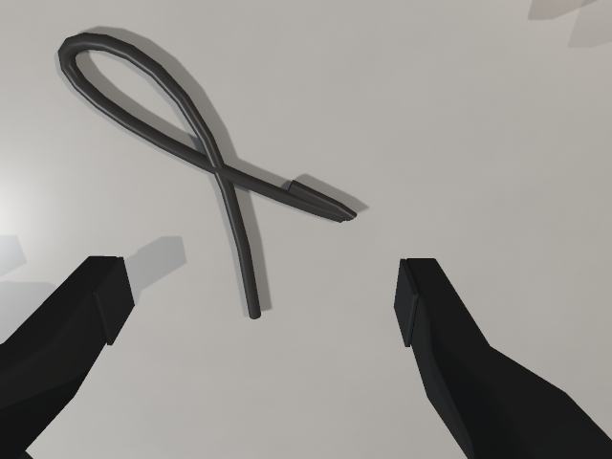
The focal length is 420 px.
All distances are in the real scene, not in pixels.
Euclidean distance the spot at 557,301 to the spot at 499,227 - 6.1 cm.
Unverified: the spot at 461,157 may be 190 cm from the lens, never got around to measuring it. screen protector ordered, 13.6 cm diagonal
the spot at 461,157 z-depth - 19.8 cm.
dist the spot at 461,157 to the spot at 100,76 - 16.9 cm.
